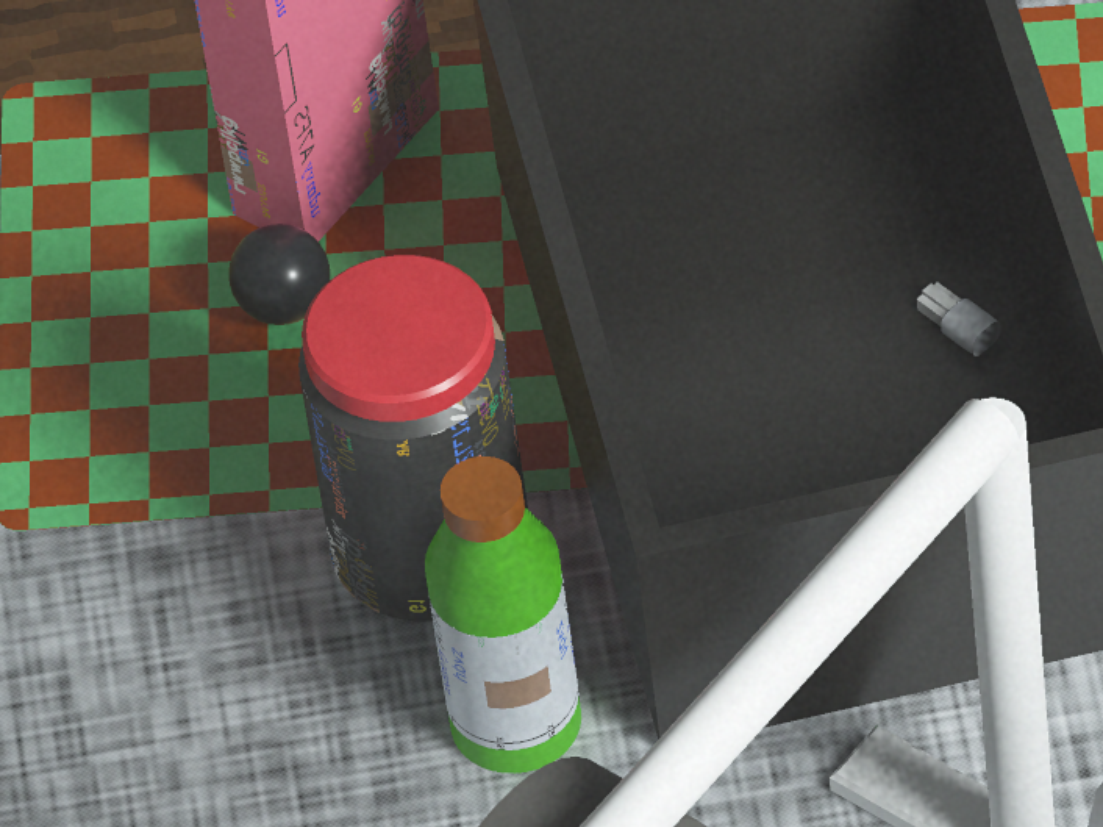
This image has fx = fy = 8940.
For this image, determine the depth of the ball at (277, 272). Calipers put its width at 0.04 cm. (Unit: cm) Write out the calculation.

0.04 cm can't be right, so I'll go by the picture.
Physical size ~ 3.6 cm
Opposite edges: (237, 246), (312, 296)
Size in the image = sqrt((312 - 237)**2 + (296 - 246)**2) = 90 px
Depth = focal length * physical size / size in the image = 8940 * 3.6 / 90 = 357.6 cm
